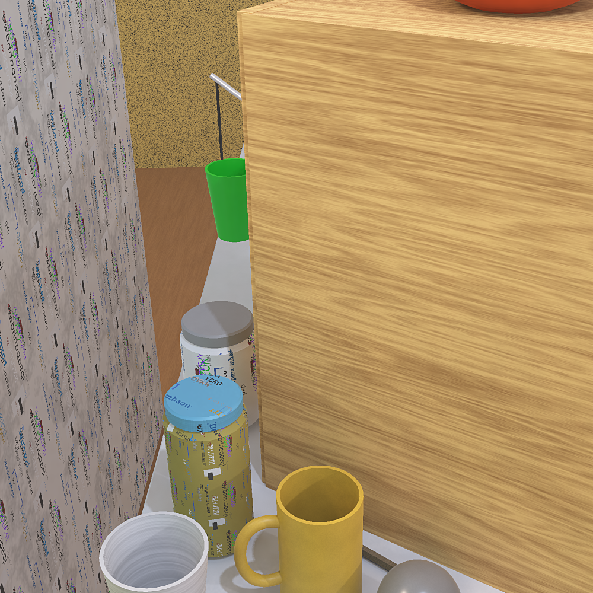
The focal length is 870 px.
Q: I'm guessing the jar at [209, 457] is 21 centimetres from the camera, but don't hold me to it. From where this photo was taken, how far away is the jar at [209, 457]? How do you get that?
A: True span ≈ 6.8 cm
Edge pixels: (168, 470), (249, 460)
Span in the image = sqrt((249 - 168)^2 + (470 - 460)^2) = 82 px
Distance from the camera = focal length * true span / span in the image = 870 * 6.8 / 82 = 72.1 cm
